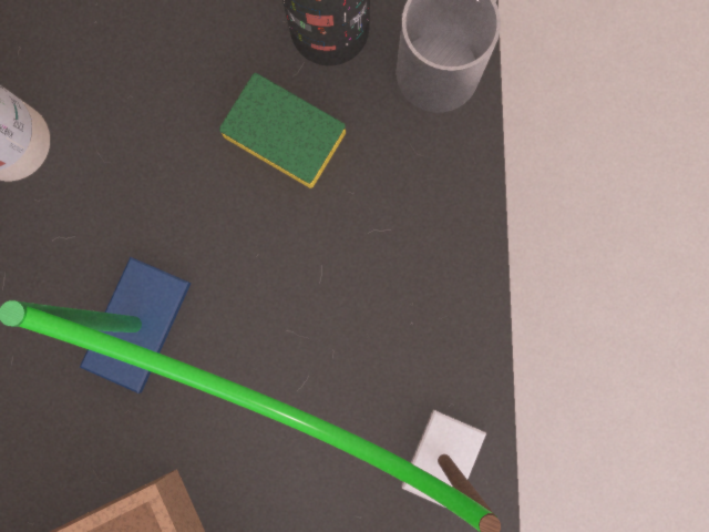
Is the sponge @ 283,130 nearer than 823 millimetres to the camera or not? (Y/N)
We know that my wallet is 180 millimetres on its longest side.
Y.
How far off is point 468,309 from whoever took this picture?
Its depth is about 722 millimetres.
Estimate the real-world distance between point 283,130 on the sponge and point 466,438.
About 323 millimetres apart.
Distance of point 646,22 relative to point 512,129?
Roughly 376 millimetres in a straight line.
